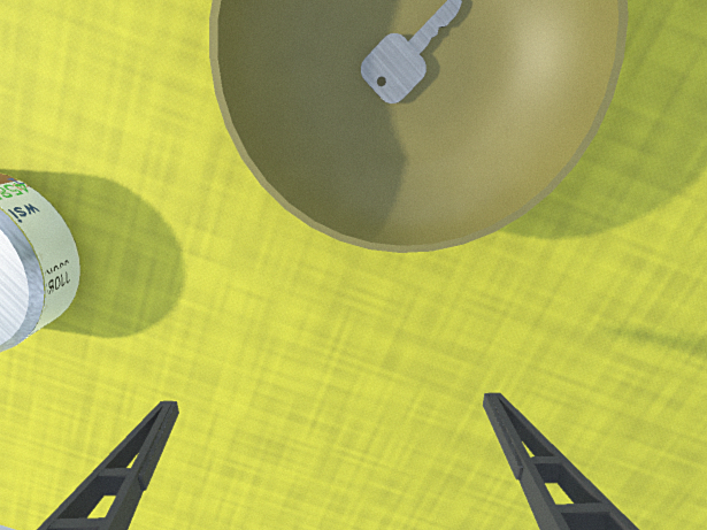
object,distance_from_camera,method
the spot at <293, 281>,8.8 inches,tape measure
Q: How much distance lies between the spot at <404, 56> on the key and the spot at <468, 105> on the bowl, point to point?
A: 1.4 inches.
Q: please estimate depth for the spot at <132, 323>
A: 9.2 inches.
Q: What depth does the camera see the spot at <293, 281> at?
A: 8.8 inches.
